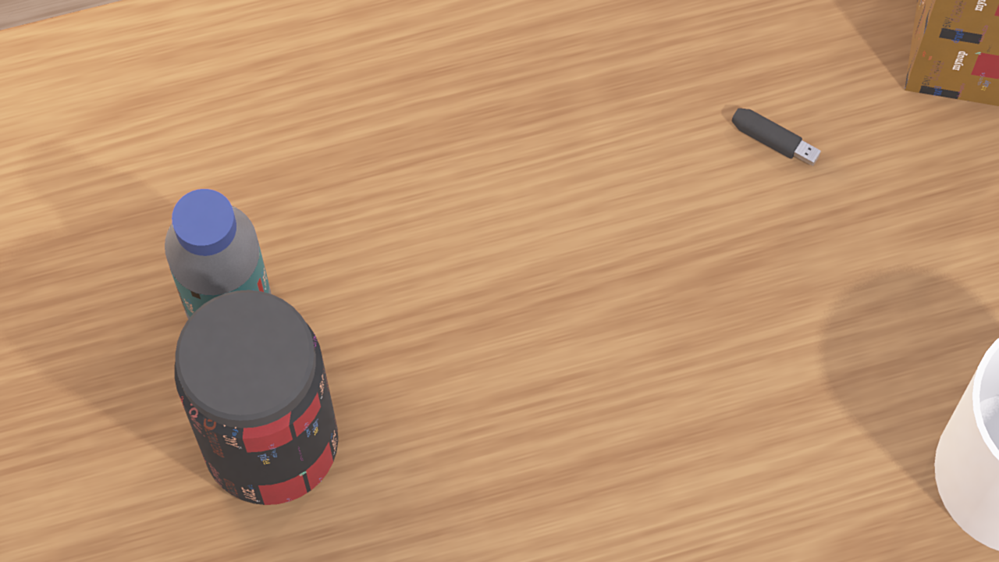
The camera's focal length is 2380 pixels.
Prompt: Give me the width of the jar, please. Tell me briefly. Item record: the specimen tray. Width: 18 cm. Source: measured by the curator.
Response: 6.7 cm

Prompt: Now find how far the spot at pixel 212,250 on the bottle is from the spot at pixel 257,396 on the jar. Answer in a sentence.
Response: The distance is about 9.6 cm.

